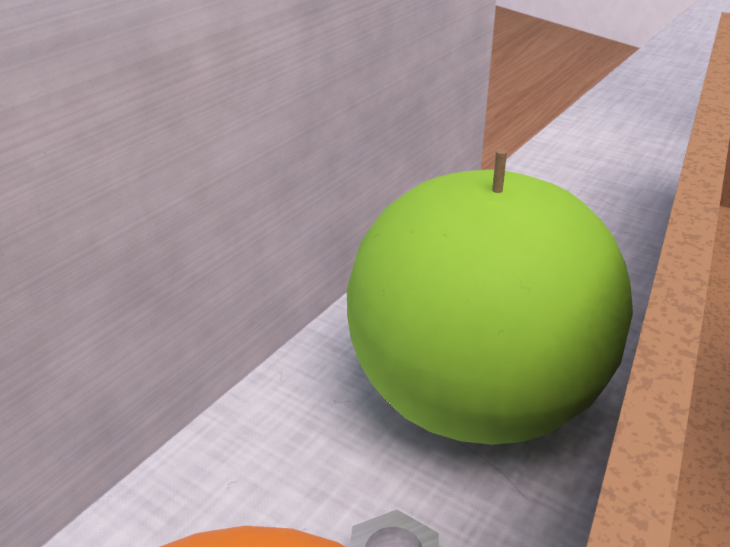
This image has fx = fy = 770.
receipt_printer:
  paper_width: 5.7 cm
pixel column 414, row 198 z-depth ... 18.8 cm.
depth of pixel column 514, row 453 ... 20.2 cm.
